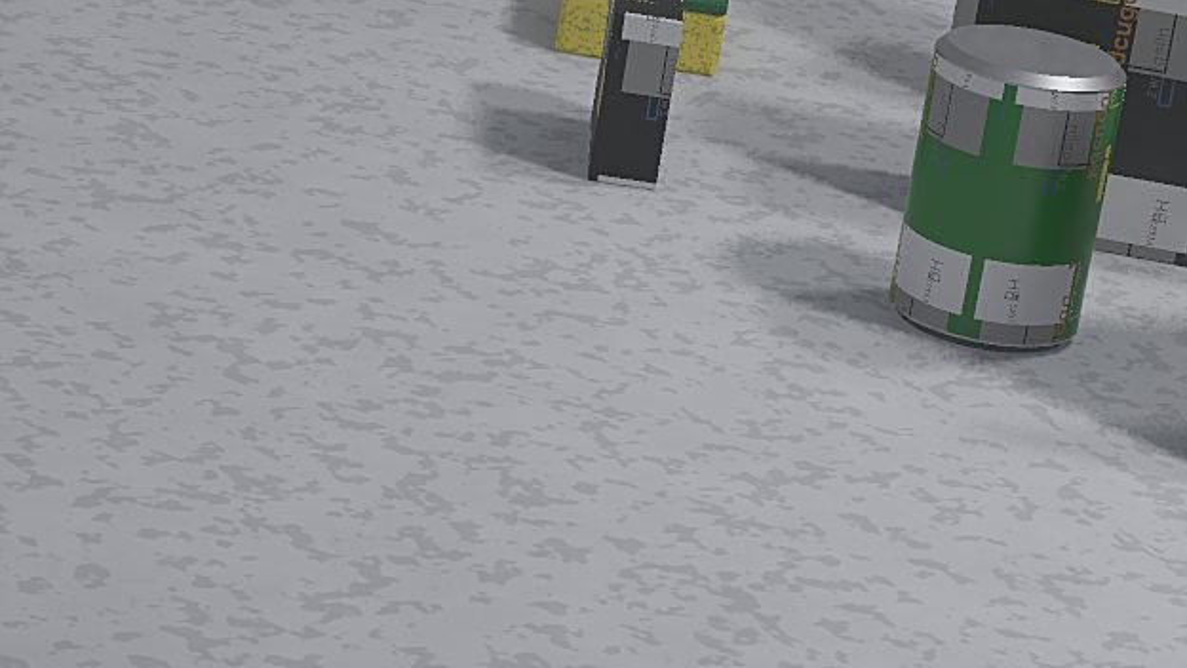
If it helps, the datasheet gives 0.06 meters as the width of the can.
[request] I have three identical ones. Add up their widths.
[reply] 0.18 meters.
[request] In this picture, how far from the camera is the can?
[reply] 1.31 meters.
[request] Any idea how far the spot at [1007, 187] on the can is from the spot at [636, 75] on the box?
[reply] 0.16 meters.
